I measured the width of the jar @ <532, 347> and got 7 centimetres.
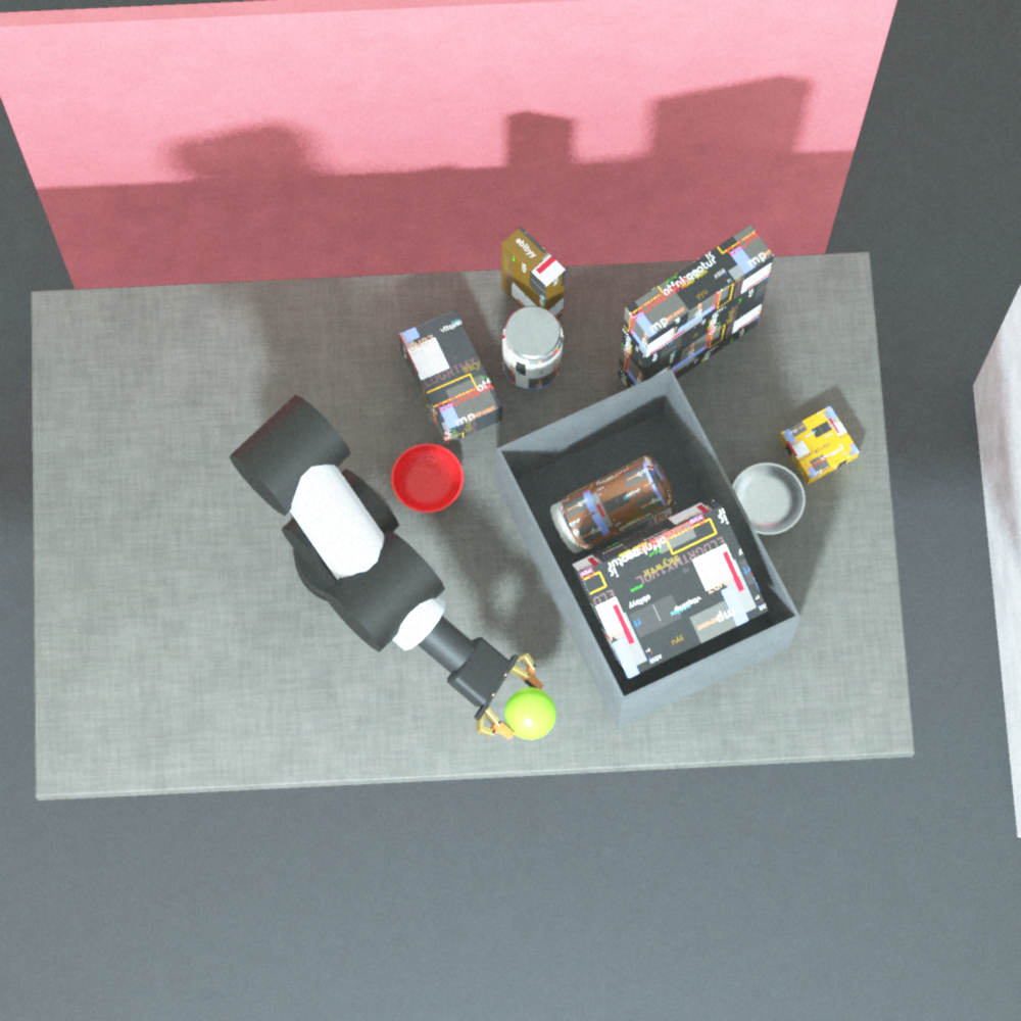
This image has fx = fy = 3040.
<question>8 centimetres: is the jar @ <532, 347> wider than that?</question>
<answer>no</answer>
